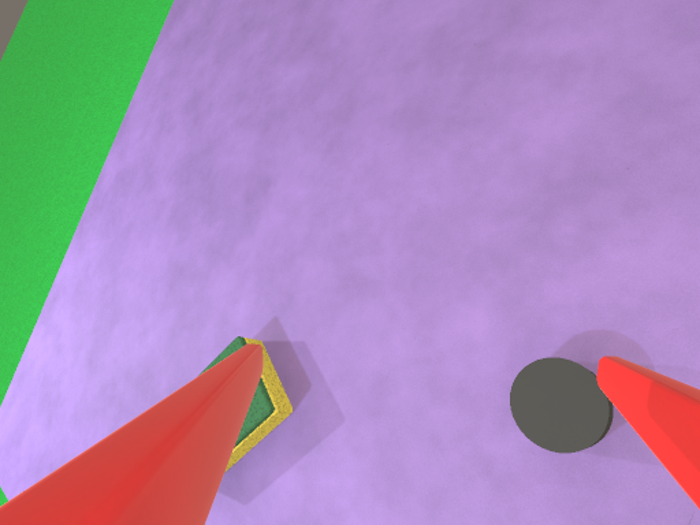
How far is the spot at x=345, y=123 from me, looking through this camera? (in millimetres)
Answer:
Around 388 mm
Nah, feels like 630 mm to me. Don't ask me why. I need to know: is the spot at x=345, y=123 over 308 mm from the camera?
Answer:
Yes
